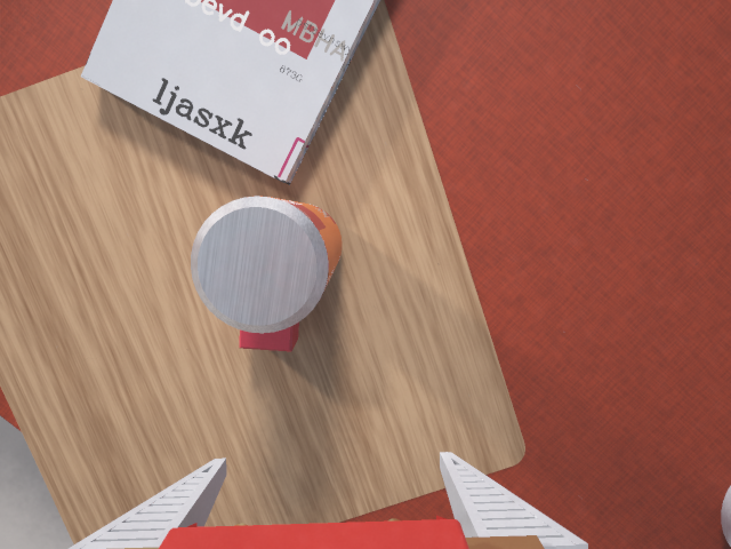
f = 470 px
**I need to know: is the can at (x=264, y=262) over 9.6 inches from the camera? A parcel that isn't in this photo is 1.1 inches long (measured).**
No.

